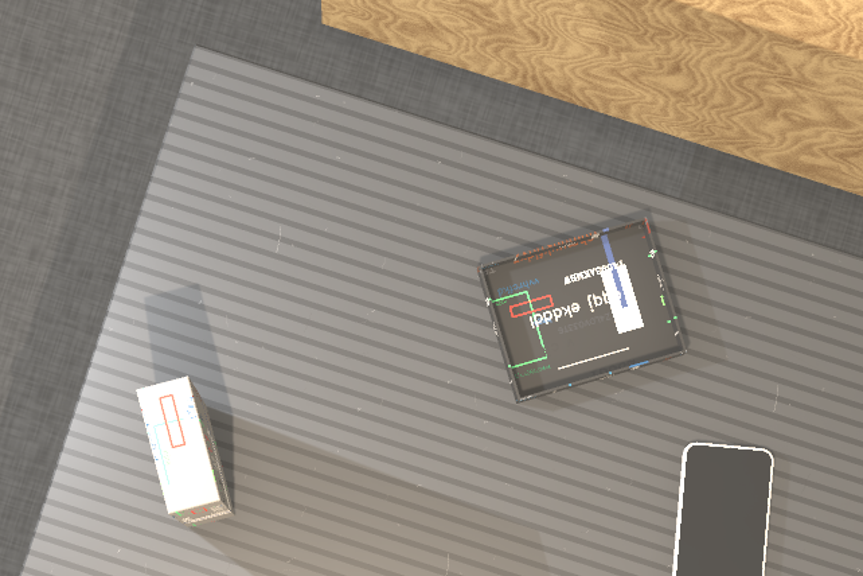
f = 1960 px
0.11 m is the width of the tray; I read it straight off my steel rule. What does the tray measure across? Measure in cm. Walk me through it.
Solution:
Physical span ≈ 11.0 cm (as stated)
Answer: 11.0 cm
